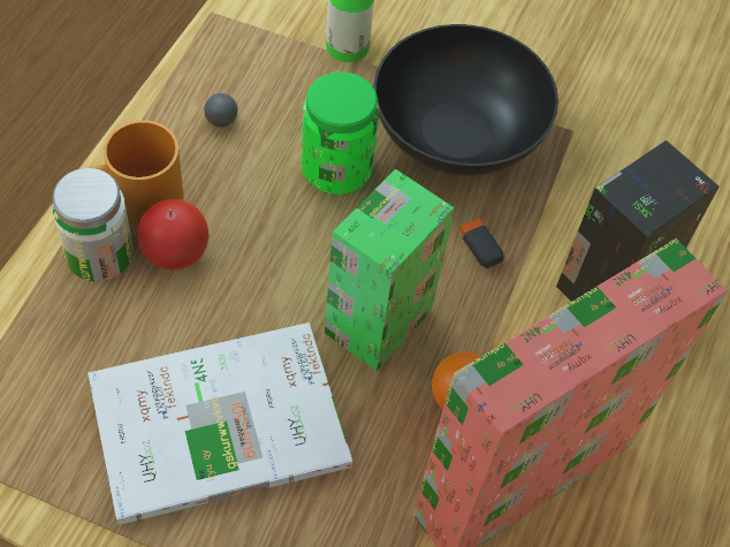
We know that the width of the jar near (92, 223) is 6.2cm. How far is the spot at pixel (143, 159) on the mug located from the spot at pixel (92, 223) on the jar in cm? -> It comes to 15.1cm.
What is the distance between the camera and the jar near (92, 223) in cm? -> The camera is 103.8cm from the jar near (92, 223).
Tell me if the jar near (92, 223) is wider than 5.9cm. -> Yes.
